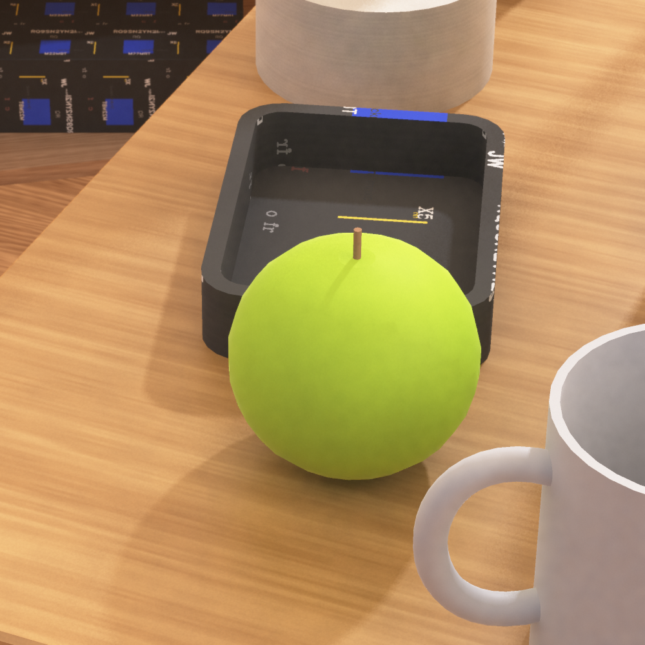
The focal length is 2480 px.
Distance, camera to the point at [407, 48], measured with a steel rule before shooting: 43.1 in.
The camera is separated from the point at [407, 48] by 43.1 in.
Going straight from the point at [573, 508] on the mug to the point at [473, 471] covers 1.3 in.
